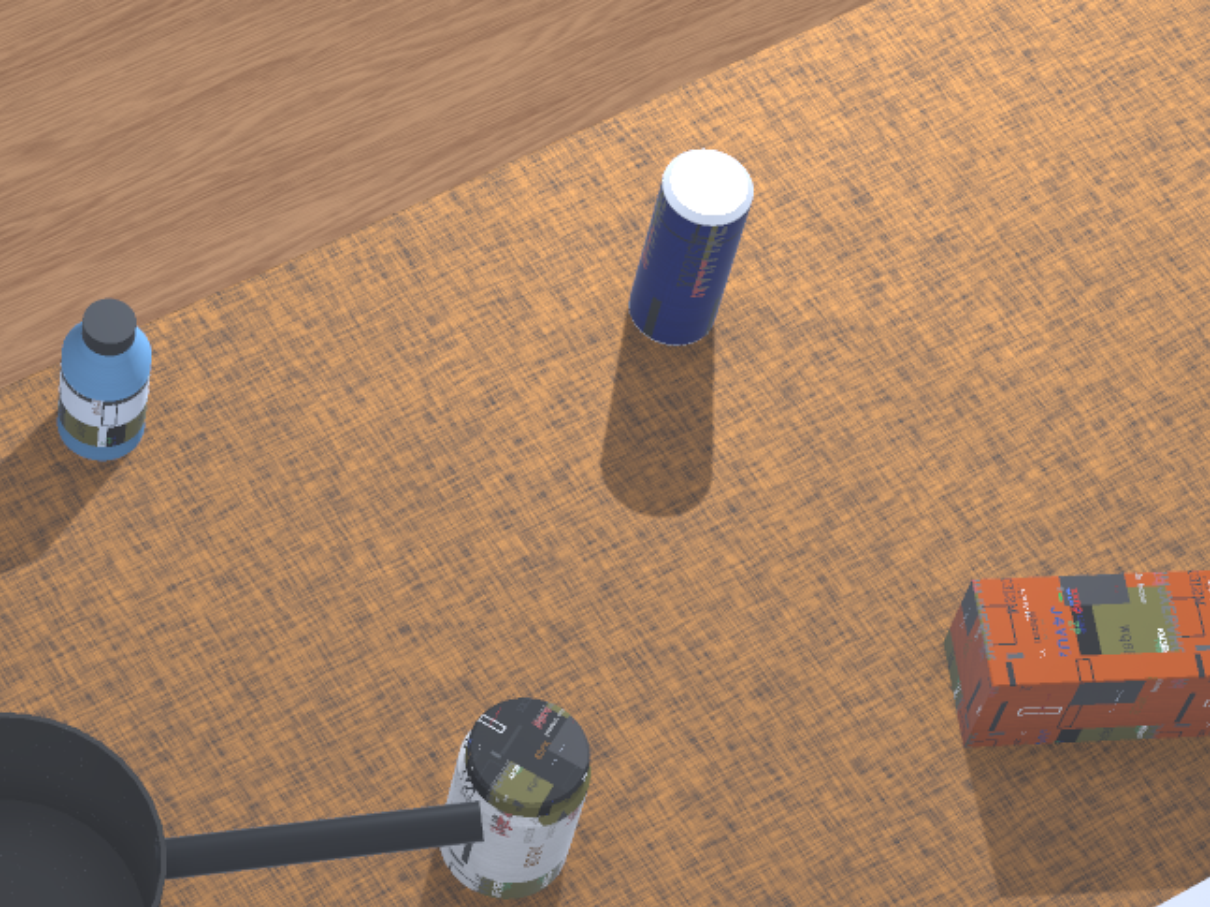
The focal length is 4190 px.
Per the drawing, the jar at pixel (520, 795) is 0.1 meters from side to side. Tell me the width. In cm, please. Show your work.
Physical span ≈ 10.0 cm (as stated)
So the width is 10.0 cm.
